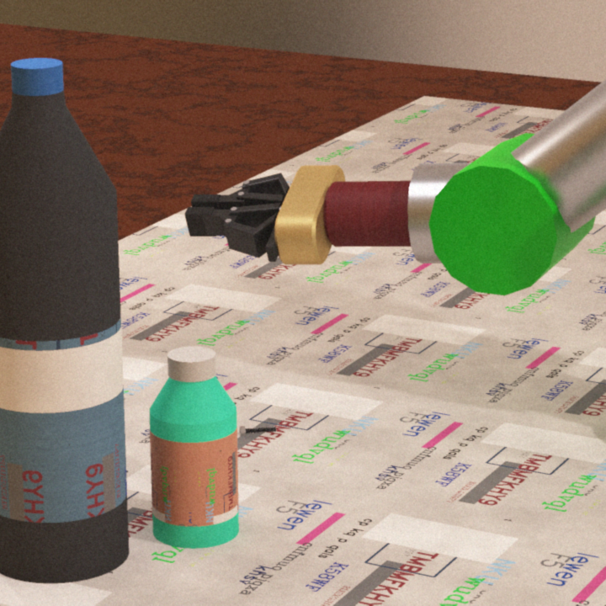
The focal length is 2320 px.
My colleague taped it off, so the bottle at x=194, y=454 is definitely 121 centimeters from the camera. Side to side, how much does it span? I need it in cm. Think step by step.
Distance from the camera = 121.0 cm (as stated)
Endpoints: (150, 448), (236, 446)
Size in pixels = √((236 - 150)² + (448 - 446)²) = 86 px
Physical size = distance from the camera · size in pixels / focal length = 121.0 · 86 / 2320 = 4.5 cm
